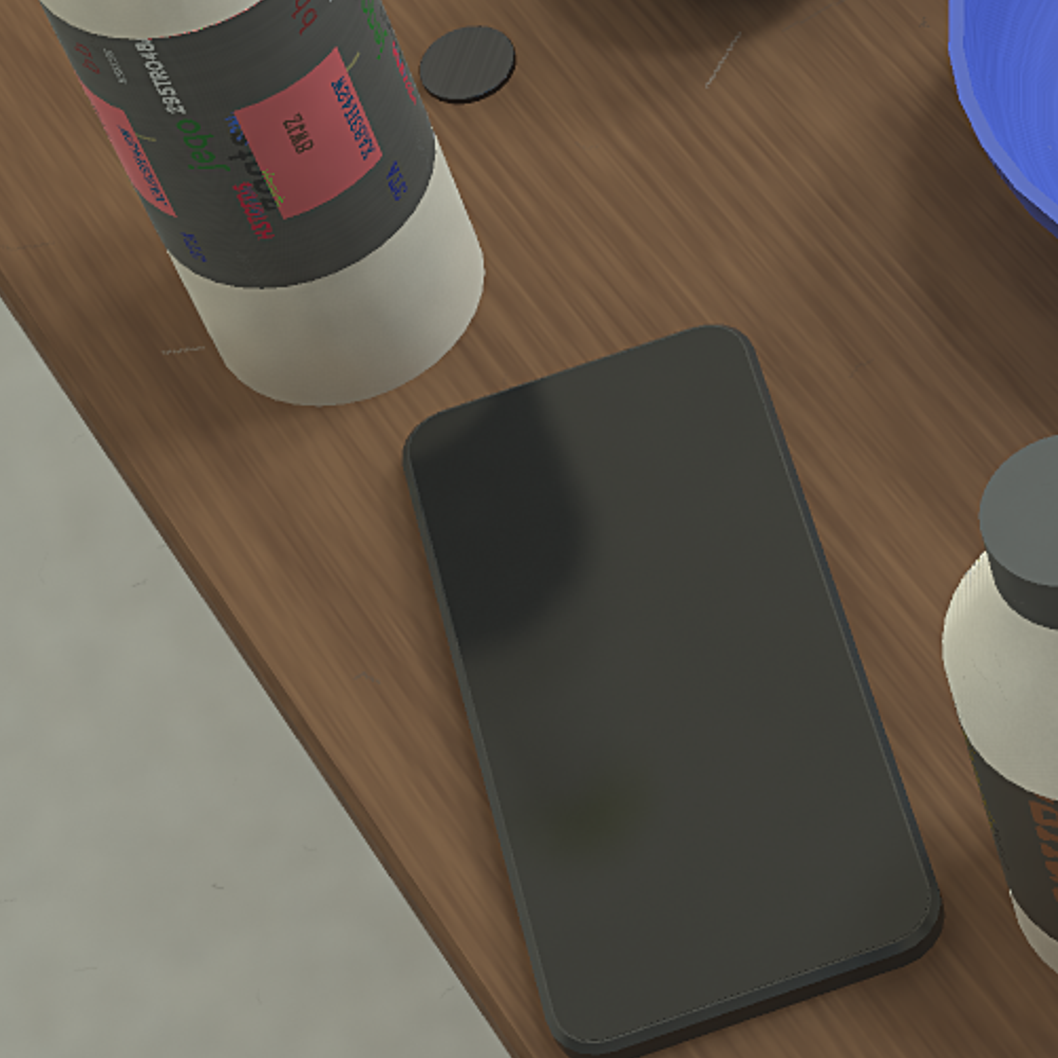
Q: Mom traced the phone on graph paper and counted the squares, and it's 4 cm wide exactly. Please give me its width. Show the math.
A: Actual size = 4.0 cm (your figure)
Answer: 4.0 cm
